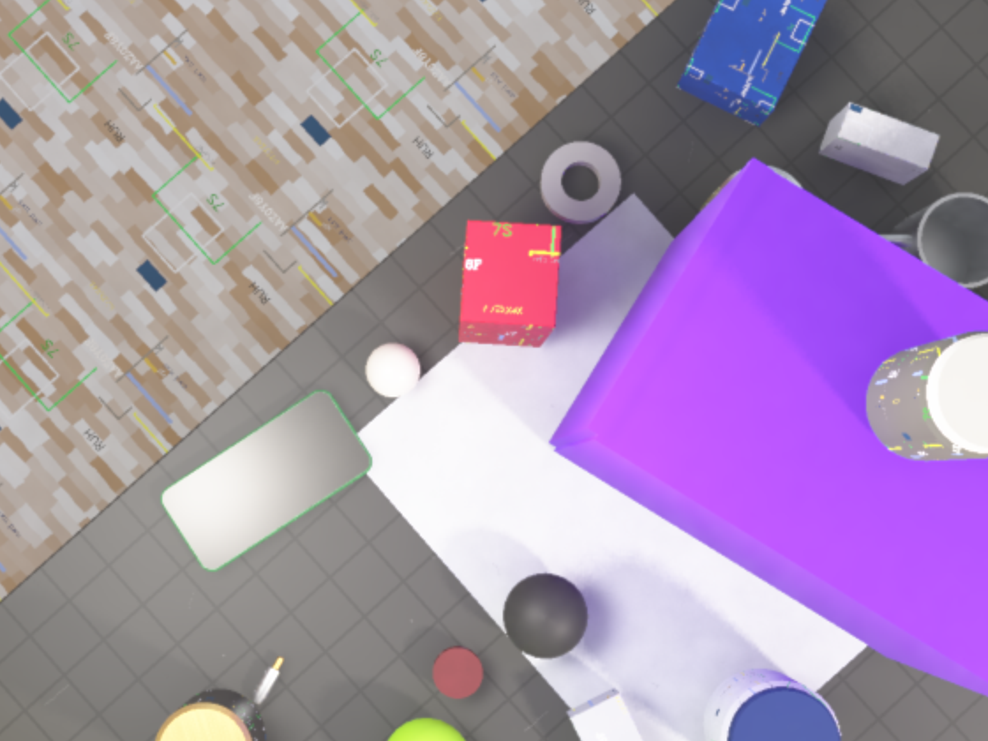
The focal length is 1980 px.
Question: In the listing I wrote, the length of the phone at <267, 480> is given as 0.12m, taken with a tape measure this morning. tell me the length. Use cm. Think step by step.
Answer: Actual size: about 12.0 cm (as stated)
So the length is 12.0 cm.
